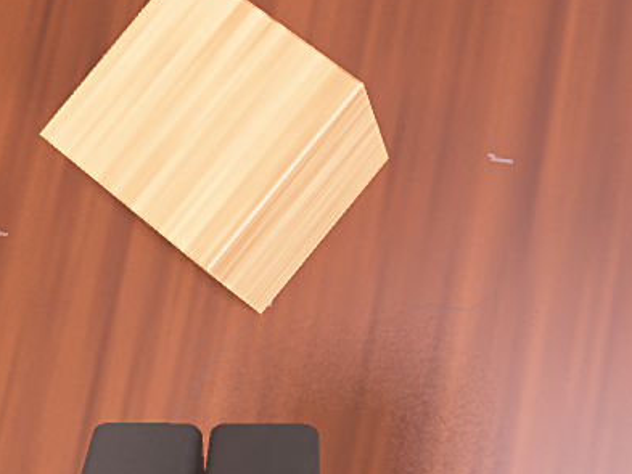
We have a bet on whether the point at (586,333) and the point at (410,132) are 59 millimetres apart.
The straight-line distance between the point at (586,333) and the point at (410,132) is 56 millimetres.
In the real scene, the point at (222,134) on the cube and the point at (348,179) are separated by 35 millimetres, point to point.
